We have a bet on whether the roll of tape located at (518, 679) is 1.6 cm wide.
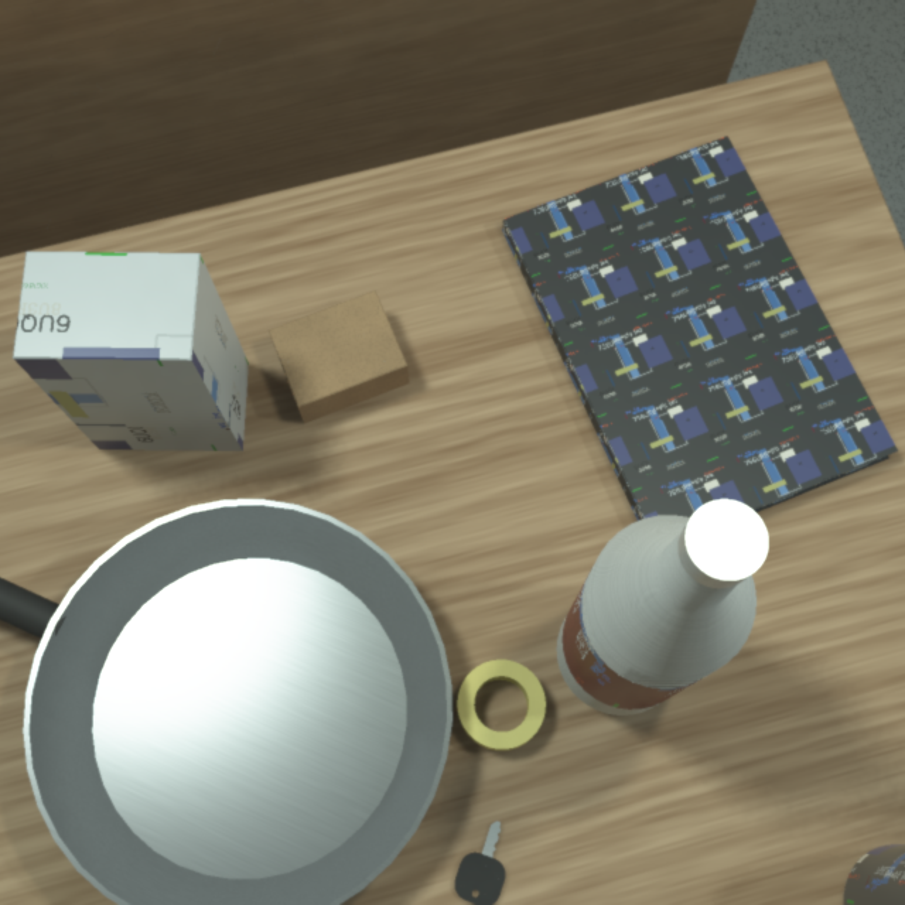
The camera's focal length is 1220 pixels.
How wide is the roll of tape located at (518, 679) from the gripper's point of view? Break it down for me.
Depth ≈ 70.7 cm
Edge pixels: (458, 704), (545, 704)
Span in pixels = 545 - 458 = 87 px
Physical span = depth * span in pixels / focal length = 70.7 * 87 / 1220 = 5.0 cm
